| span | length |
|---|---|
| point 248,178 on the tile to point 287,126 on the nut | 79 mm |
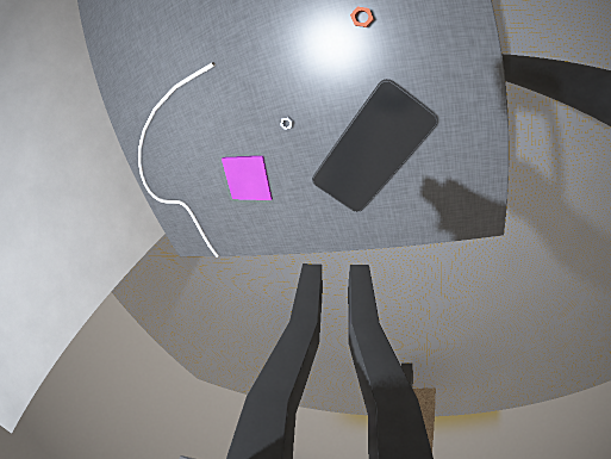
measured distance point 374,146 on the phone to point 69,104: 551 mm
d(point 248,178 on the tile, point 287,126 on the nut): 79 mm
